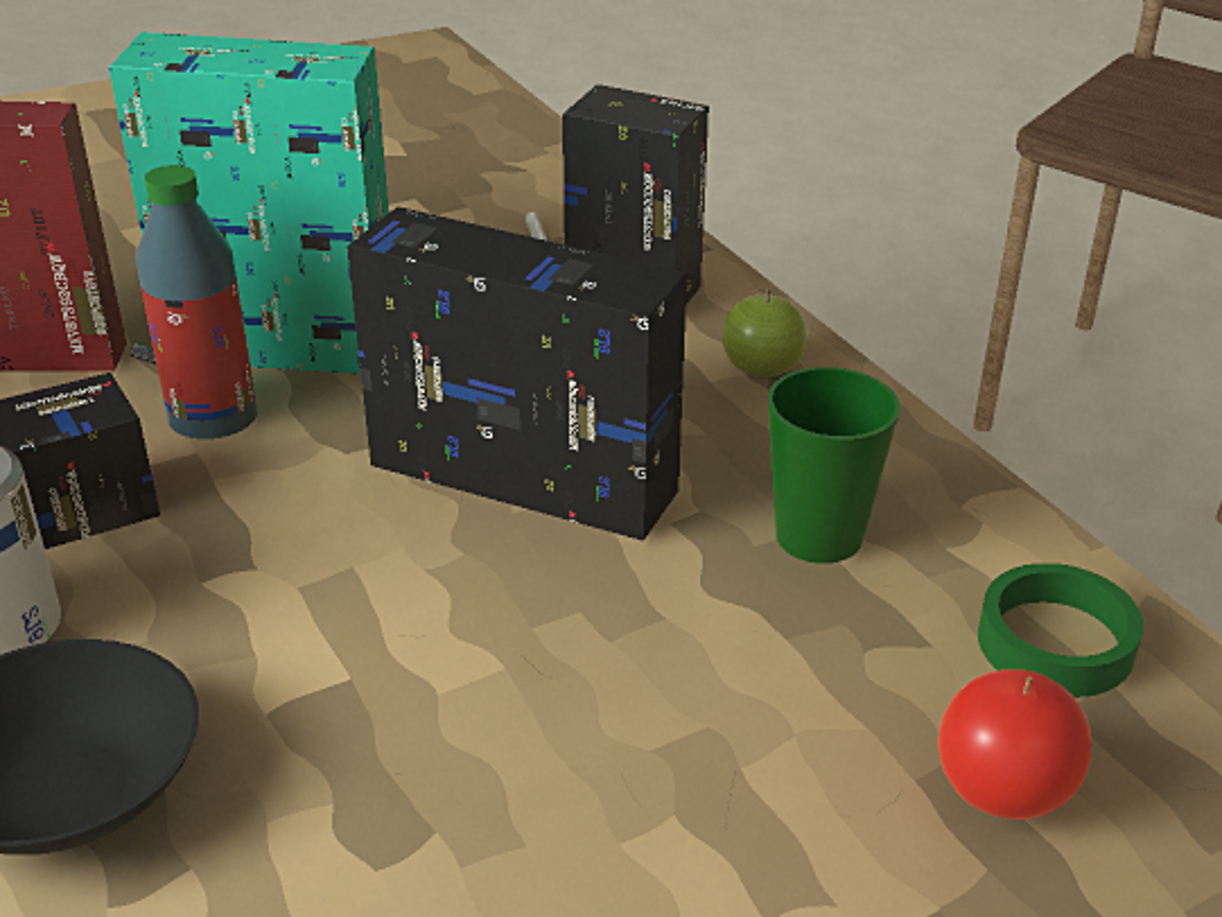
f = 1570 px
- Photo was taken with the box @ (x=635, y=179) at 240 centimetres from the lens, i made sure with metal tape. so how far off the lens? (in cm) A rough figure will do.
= 240
